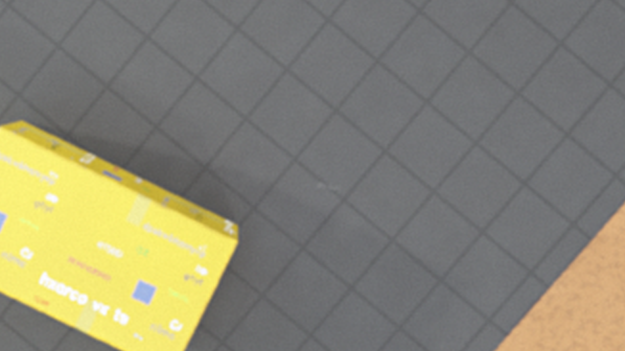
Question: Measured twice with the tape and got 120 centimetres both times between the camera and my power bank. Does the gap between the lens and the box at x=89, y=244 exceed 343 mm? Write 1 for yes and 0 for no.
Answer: 0

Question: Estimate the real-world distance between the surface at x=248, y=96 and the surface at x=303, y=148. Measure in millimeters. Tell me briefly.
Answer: They're about 26 mm apart.

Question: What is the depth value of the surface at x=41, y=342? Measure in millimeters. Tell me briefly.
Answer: Maybe 321 mm.

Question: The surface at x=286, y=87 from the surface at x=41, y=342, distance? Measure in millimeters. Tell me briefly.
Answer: ~121 mm

